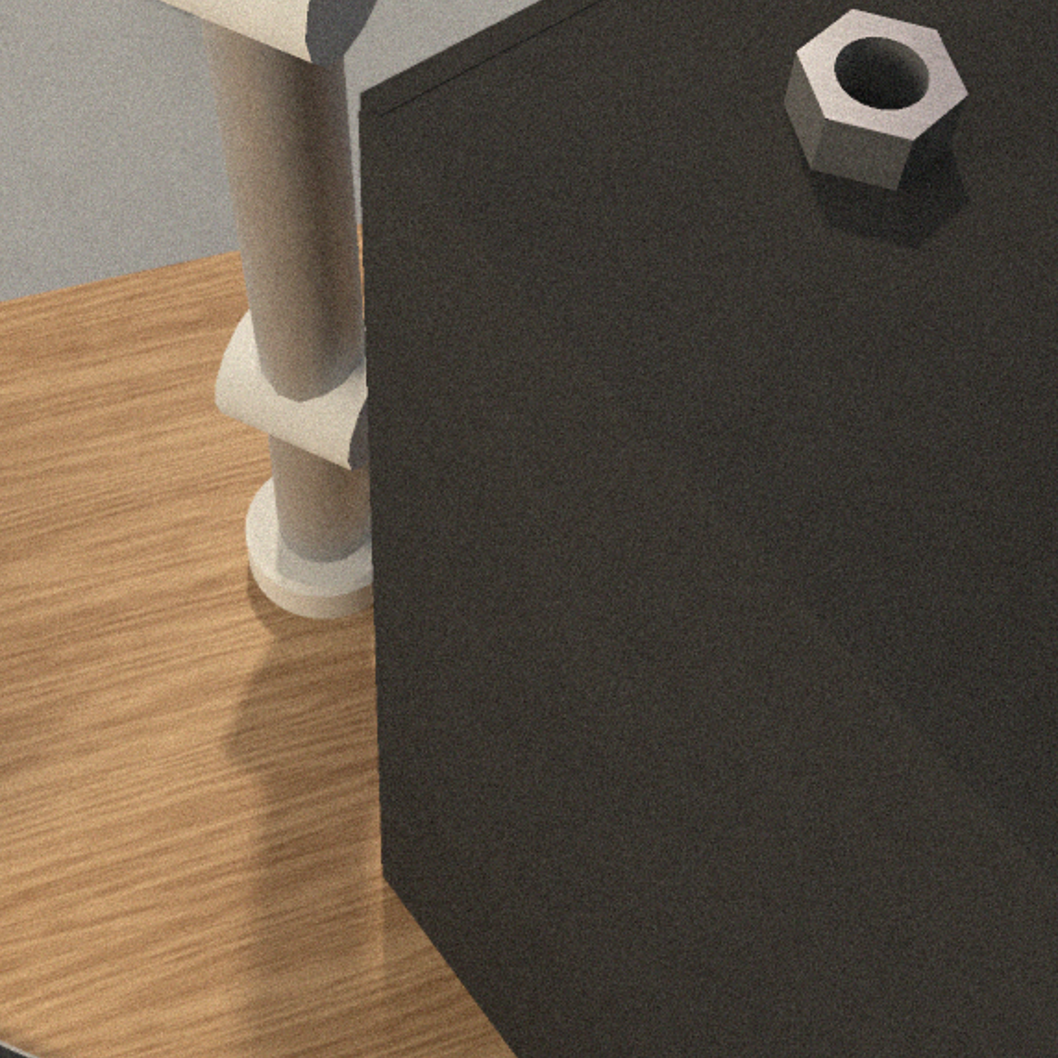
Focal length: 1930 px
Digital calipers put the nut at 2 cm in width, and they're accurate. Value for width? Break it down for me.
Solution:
Physical span ≈ 2.0 cm, as given
There's nothing to calculate: the width is 2.0 cm.
